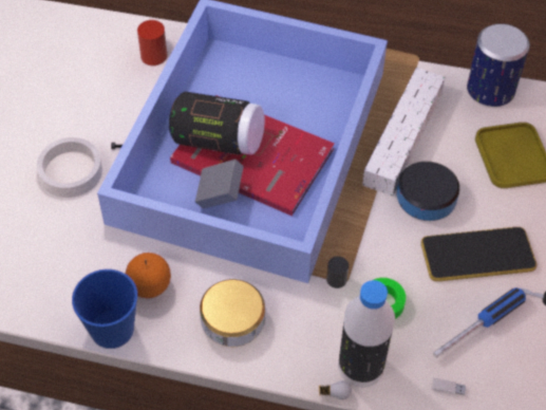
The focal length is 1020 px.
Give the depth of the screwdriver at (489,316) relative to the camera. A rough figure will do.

roughly 1.3 meters

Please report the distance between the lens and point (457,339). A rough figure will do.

roughly 1.3 meters

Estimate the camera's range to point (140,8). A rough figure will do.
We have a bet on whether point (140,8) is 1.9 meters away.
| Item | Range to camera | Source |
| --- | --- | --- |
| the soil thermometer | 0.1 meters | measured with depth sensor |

roughly 2.9 meters

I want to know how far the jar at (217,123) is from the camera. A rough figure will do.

roughly 1.4 meters

